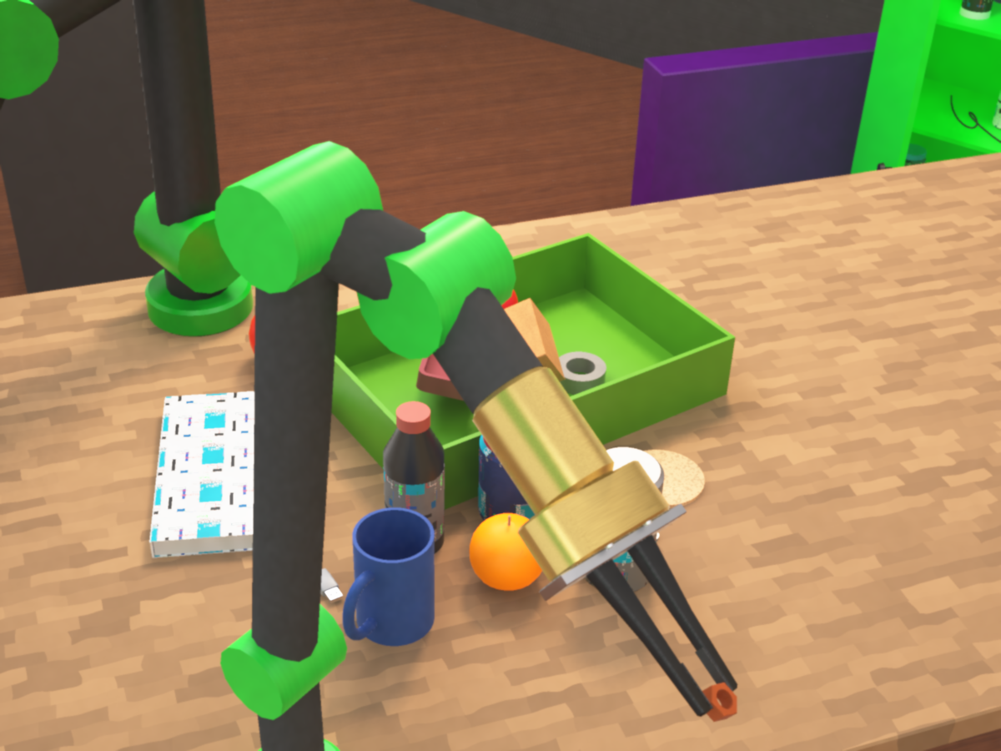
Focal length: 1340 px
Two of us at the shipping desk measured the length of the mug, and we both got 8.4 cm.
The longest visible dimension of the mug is 8.4 cm.
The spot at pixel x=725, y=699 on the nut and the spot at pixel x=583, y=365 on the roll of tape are 59 cm apart.
